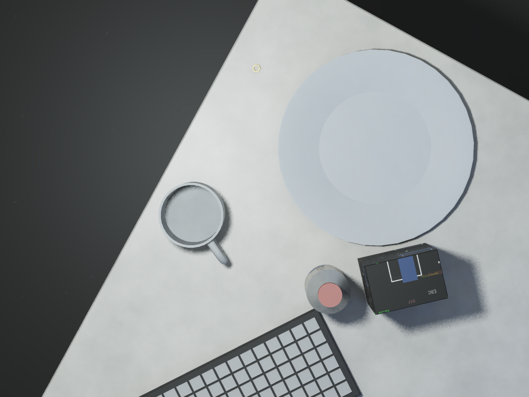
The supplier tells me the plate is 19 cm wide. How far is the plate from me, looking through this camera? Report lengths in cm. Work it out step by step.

True size ≈ 19.0 cm (your figure)
Edges: (285, 110), (466, 184)
Size in pixels = √((466 − 285)² + (184 − 110)²) = 196 px
Focal length ≈ 1640 px
Depth = focal length × true size / size in pixels = 1640 × 19.0 / 196 = 159.0 cm
